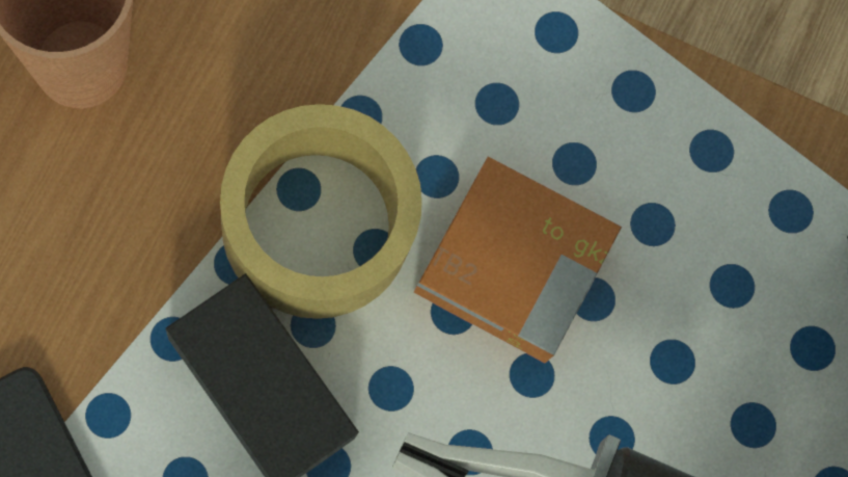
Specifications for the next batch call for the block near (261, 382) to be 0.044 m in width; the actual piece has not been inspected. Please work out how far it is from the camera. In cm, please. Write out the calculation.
True size: about 5.0 cm
Edge pixels: (219, 412), (302, 353)
Size in the image = sqrt((302 - 219)^2 + (412 - 353)^2) = 102 px
Focal length: about 1520 px
Distance from the camera = focal length * true size / size in the image = 1520 * 5.0 / 102 = 74.5 cm
